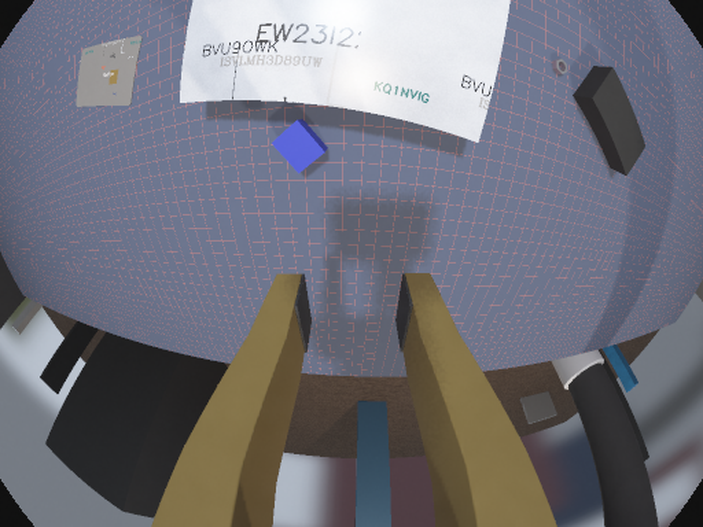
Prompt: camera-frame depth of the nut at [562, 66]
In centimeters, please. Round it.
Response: About 9cm

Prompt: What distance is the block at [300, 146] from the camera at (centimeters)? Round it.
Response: About 12cm

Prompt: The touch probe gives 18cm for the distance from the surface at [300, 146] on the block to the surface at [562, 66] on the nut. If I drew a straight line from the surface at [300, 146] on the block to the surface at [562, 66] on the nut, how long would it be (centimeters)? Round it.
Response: 18cm

